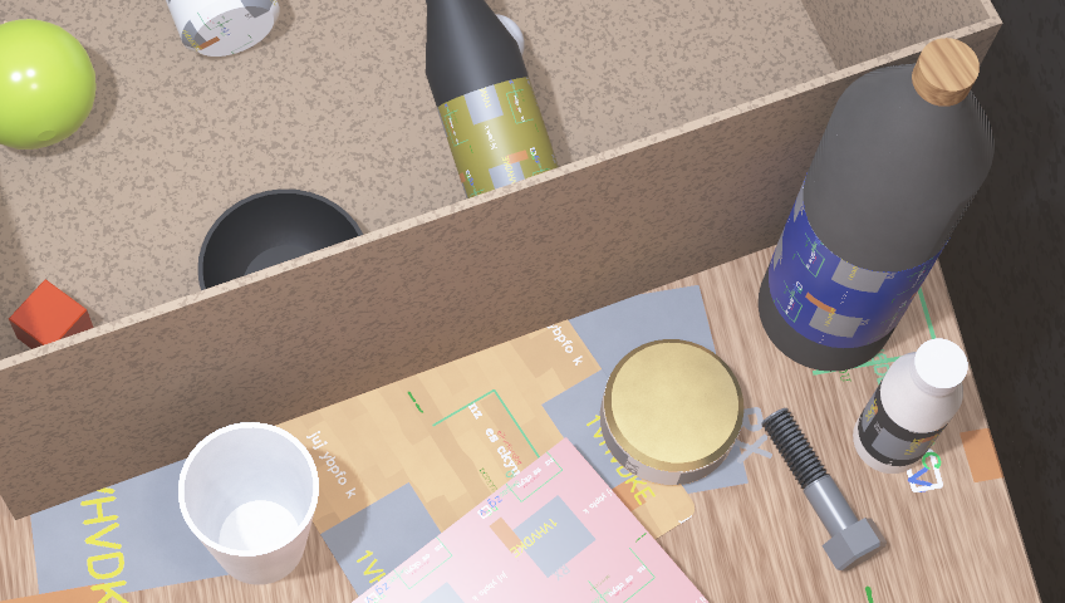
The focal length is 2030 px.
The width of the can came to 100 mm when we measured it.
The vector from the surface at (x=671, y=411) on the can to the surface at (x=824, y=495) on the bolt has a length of 122 mm.
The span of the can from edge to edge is 100 mm.
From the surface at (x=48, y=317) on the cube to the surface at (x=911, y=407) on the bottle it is 600 mm.
